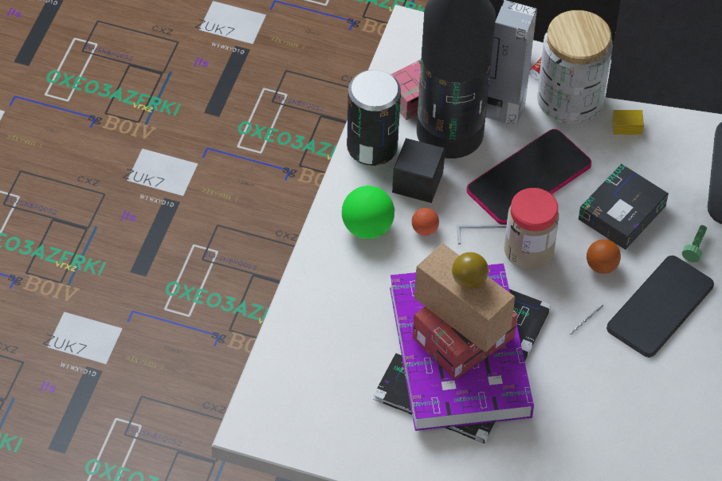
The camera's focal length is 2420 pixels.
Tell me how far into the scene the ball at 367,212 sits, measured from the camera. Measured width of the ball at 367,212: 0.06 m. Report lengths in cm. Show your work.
Real span = 6.0 cm (your figure)
Opposite edges: (342, 212), (394, 212)
Apparent span = 394 − 342 = 52 px
Distance = focal length × real span ÷ apparent span = 2420 × 6.0 ÷ 52 = 279.2 cm
